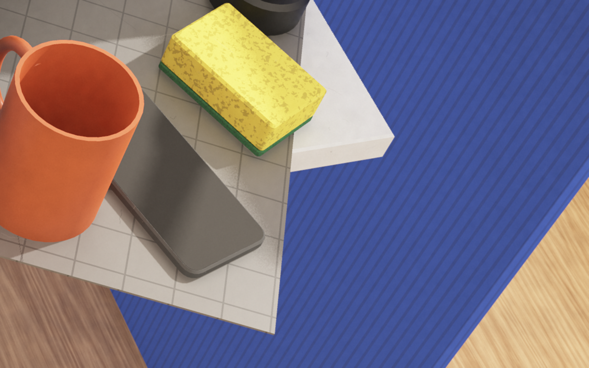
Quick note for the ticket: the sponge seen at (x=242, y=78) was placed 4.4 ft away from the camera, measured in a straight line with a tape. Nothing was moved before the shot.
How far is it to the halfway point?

Going by the figure you gave, it's 2.2 ft.

